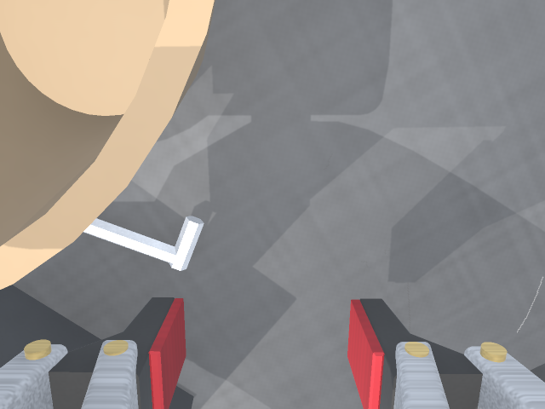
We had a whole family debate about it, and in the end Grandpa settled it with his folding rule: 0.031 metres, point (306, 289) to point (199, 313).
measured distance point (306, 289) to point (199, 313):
0.031 metres
